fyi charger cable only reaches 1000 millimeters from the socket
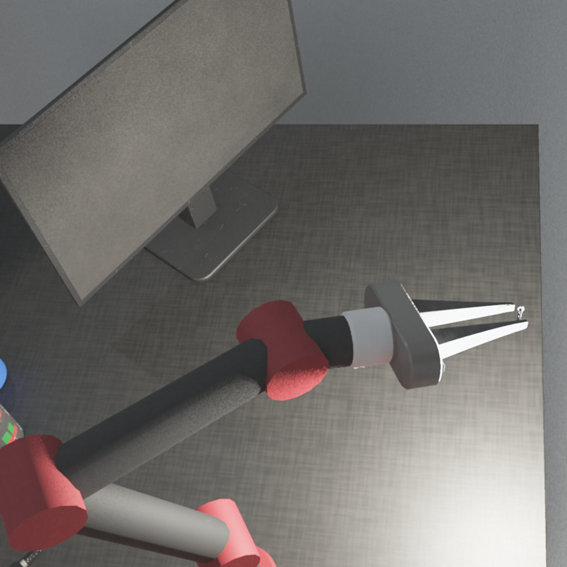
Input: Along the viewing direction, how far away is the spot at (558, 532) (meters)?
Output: 1.84 m
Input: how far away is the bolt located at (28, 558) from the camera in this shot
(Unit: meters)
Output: 1.286 m
